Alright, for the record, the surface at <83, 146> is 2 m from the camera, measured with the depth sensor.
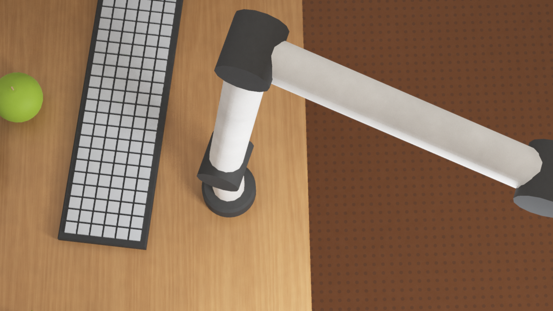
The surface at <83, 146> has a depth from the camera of 2 m.
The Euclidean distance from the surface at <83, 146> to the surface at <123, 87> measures 0.1 m.
